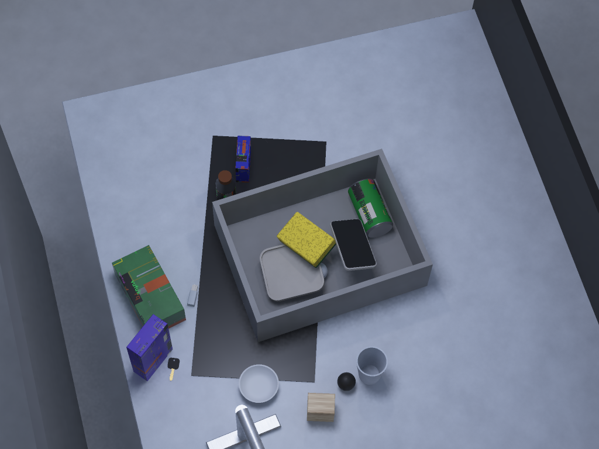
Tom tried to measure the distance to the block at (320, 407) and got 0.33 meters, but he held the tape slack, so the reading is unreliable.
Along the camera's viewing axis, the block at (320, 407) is 2.81 meters out.
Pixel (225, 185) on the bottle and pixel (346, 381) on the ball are 0.51 meters apart.
